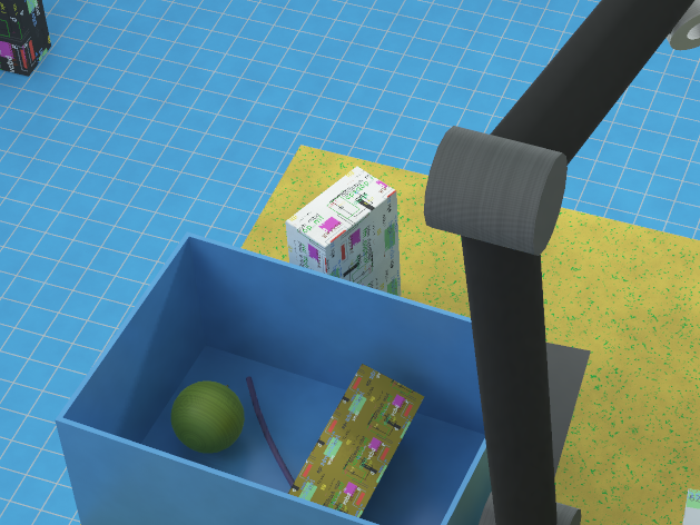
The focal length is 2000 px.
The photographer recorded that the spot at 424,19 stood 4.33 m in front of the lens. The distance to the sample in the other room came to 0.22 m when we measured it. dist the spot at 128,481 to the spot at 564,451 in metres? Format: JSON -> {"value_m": 0.52}
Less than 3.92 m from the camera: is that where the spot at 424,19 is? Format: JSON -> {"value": false}
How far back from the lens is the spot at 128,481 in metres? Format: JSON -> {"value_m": 2.19}
